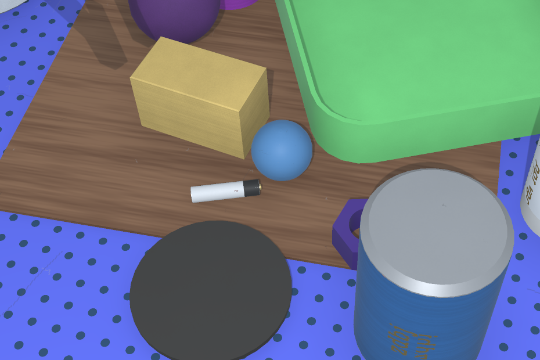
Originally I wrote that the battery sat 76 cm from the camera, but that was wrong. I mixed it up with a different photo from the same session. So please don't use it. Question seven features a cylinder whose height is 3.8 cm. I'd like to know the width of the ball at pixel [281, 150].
About 3.8 cm.
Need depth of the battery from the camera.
About 54.7 cm.
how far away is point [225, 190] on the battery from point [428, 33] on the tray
About 20.8 cm.
